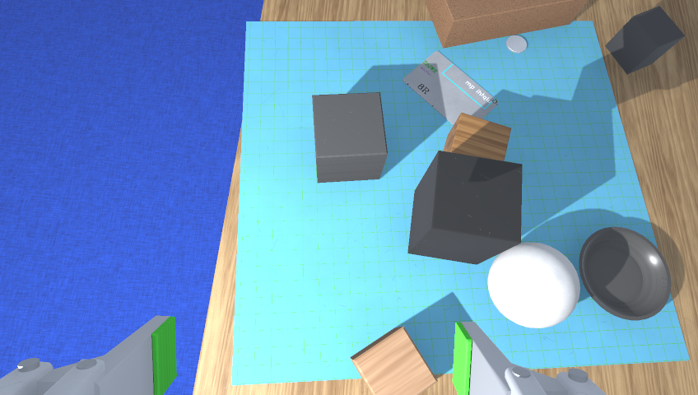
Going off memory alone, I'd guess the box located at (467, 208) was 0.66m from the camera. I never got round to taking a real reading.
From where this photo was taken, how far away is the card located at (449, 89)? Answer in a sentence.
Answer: The distance between the lens and the card located at (449, 89) is 0.423m.
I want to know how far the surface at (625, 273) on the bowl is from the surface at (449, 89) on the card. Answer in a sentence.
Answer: Measured in 3D, the distance from the surface at (625, 273) on the bowl to the surface at (449, 89) on the card is 0.234m.
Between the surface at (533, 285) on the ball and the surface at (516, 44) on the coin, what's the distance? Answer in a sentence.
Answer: The distance from the surface at (533, 285) on the ball to the surface at (516, 44) on the coin is 0.273m.
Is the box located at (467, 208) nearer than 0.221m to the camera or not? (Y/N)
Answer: N.
